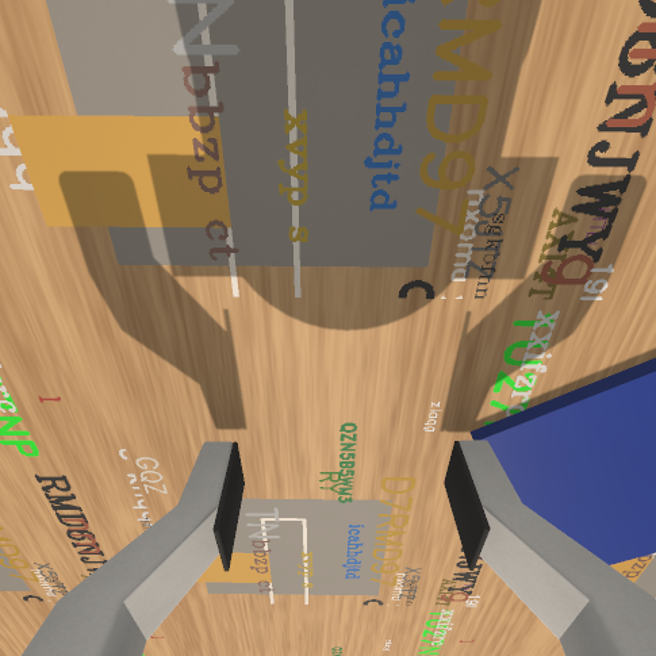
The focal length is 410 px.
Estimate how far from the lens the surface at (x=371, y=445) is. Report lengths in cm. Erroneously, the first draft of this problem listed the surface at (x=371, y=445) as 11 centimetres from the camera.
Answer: 14.4 cm.
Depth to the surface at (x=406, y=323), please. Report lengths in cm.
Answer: 11.9 cm.
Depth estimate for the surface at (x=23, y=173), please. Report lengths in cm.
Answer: 9.7 cm.
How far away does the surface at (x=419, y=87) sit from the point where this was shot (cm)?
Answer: 8.9 cm.
